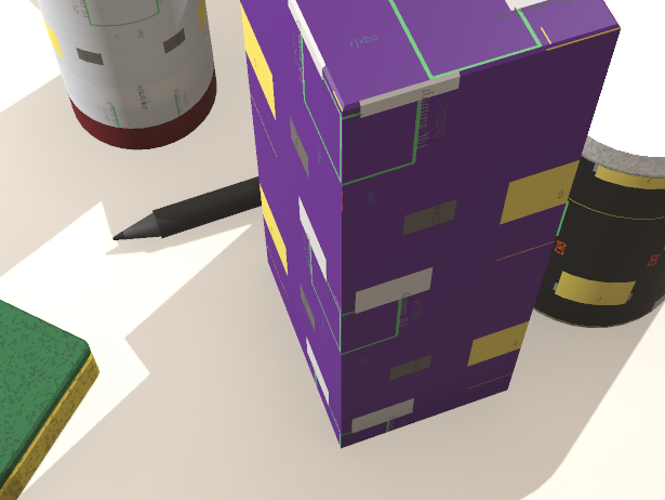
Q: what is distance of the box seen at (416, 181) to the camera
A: Depth: 27.9 cm.
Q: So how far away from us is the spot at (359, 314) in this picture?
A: 32.9 cm.
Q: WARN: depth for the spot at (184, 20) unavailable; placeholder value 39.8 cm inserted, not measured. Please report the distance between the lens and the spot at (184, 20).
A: It's roughly 43.4 cm from the lens.
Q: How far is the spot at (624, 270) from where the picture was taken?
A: About 39.7 cm.
